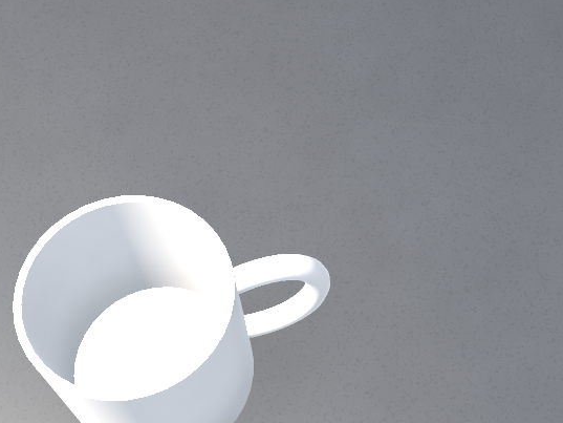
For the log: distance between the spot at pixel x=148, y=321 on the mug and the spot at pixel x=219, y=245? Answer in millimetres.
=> 88 mm
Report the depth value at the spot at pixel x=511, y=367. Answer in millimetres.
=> 419 mm
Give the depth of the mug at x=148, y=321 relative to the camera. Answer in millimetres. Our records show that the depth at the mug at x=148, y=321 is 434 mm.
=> 434 mm
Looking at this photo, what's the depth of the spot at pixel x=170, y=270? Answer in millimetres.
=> 425 mm
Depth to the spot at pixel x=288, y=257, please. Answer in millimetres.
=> 371 mm
